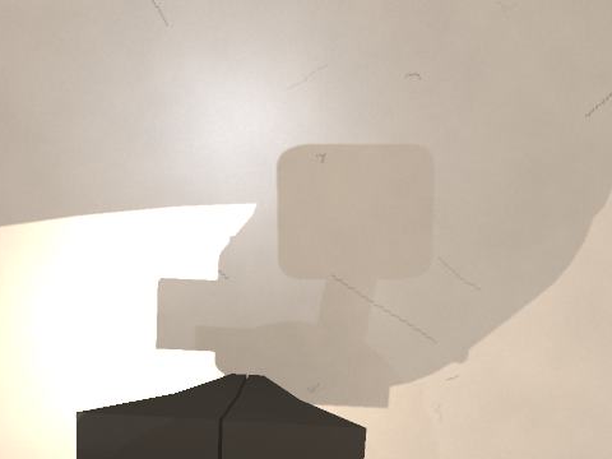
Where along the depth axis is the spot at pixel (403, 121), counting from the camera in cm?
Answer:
14.1 cm
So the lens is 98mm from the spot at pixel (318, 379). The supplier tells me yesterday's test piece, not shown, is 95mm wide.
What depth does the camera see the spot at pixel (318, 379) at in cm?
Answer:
9.8 cm
